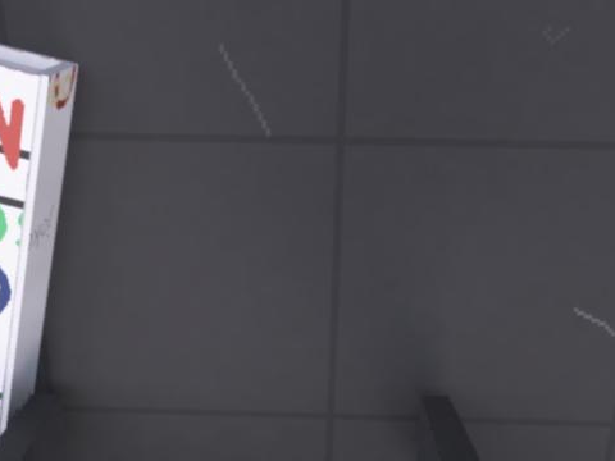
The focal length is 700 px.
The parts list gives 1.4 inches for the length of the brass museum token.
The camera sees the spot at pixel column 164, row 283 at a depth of 5 inches.
